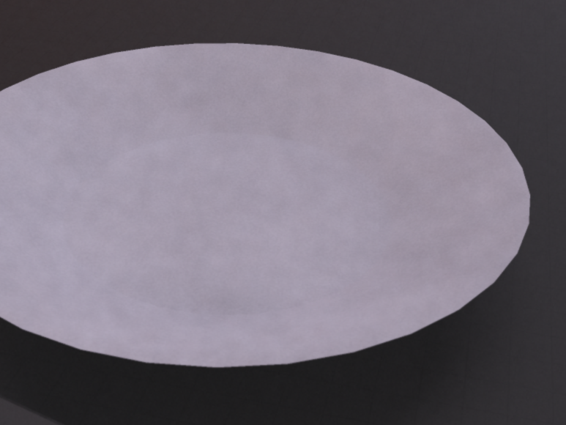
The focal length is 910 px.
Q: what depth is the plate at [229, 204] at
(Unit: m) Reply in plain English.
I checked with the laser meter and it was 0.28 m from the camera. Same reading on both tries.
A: That's 0.28 m.
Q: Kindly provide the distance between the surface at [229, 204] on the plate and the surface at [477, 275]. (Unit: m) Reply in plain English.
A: It comes to 0.085 m.
